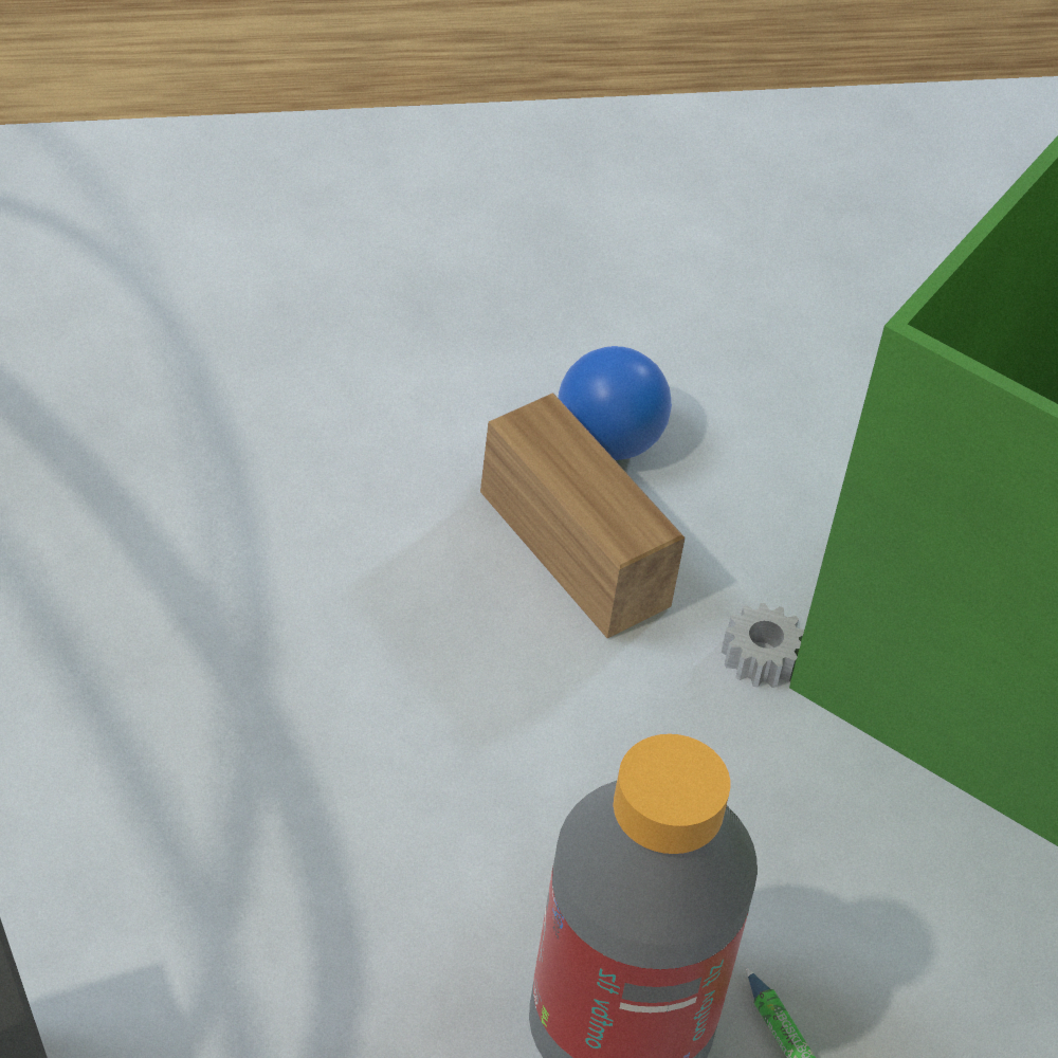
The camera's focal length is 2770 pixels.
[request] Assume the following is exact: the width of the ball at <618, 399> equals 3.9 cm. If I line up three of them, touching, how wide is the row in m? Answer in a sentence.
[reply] That would be 0.117 m.
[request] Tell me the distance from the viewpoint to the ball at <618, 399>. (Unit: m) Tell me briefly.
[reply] Depth: 0.961 m.
